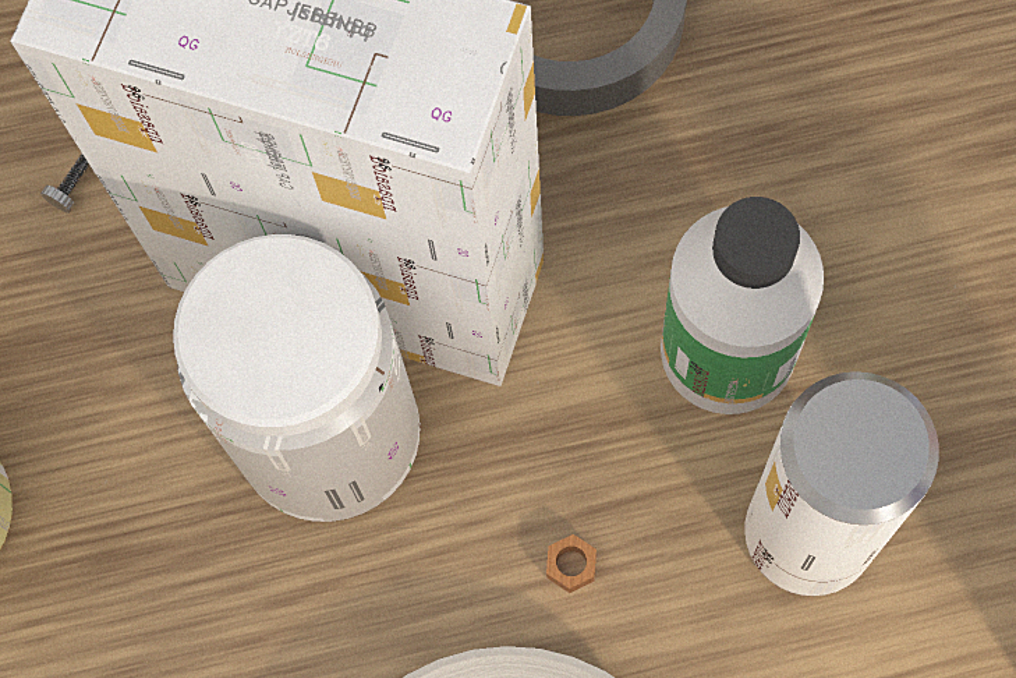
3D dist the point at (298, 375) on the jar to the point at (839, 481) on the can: 18 cm
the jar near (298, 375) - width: 7 cm
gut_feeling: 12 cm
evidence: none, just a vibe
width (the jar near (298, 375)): 7 cm
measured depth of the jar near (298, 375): 57 cm
